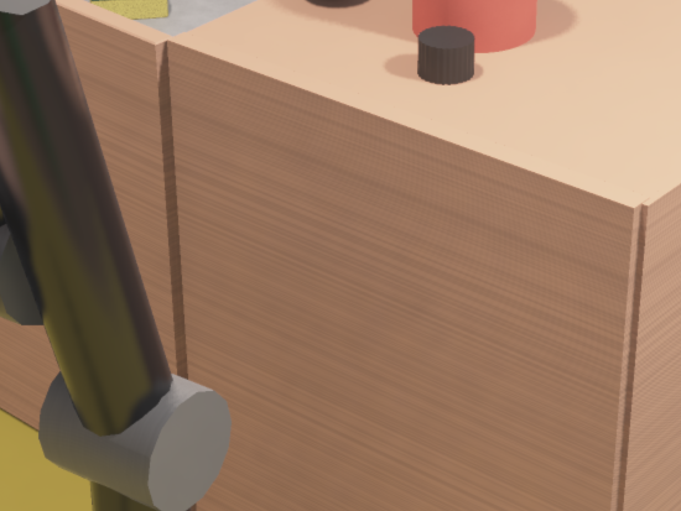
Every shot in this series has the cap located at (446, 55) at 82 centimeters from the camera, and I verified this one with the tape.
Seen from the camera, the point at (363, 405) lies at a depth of 88 centimeters.
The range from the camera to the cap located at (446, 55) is 82 centimeters.
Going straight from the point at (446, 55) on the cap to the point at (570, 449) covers 17 centimeters.
